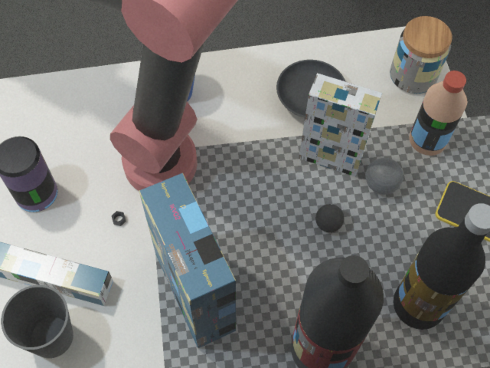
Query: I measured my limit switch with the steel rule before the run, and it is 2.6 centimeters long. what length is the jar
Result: 12.6 centimeters
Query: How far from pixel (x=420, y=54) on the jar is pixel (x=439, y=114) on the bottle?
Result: 12 centimeters
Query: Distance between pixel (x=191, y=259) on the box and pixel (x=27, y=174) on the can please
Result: 30.4 centimeters
